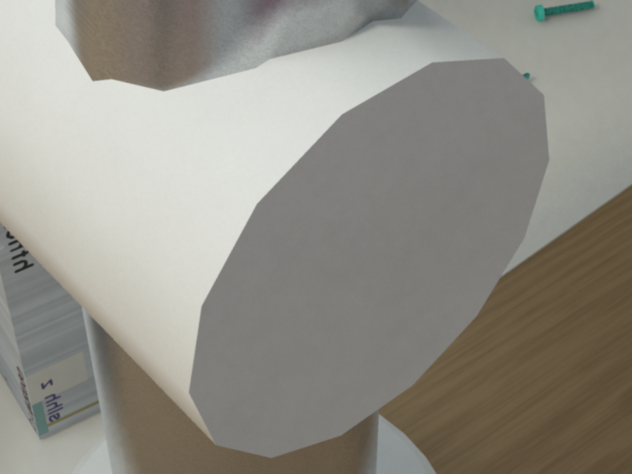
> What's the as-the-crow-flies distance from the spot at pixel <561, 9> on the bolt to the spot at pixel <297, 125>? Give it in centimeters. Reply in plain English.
Close to 44.3 centimeters.
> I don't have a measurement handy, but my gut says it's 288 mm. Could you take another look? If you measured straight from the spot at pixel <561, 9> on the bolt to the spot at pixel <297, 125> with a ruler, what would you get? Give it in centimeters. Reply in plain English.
That's roughly 44.3 centimeters.
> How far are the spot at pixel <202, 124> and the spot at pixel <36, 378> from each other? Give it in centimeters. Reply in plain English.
The distance is about 24.4 centimeters.
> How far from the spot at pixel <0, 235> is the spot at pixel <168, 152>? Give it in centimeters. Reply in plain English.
Close to 18.3 centimeters.
